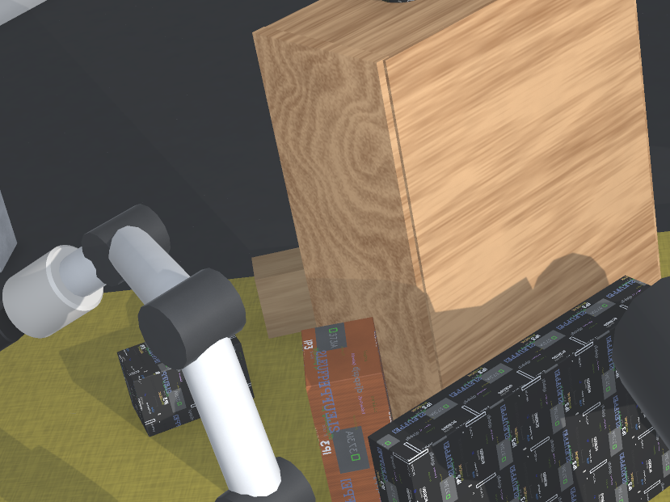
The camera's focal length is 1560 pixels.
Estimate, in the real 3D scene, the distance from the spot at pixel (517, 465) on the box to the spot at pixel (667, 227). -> 2.06 m
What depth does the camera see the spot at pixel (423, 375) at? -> 1.5 m
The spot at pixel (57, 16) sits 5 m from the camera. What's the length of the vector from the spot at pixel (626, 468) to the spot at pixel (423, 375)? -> 0.22 m
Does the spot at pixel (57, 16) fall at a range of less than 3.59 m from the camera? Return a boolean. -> False
